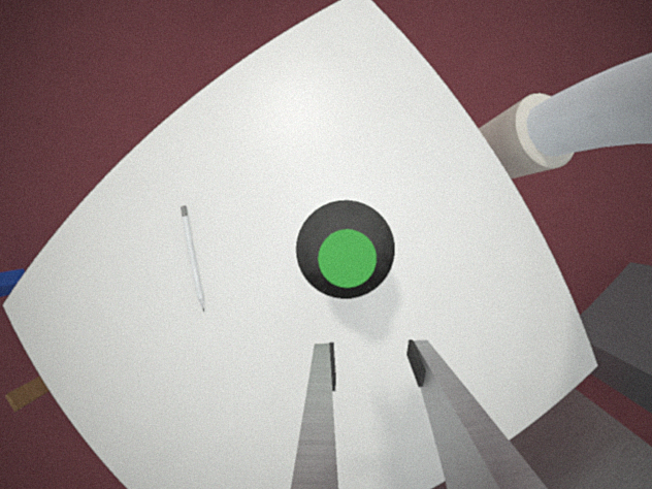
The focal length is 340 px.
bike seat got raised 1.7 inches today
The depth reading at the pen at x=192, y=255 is 14 inches.
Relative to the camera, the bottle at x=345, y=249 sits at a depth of 7 inches.
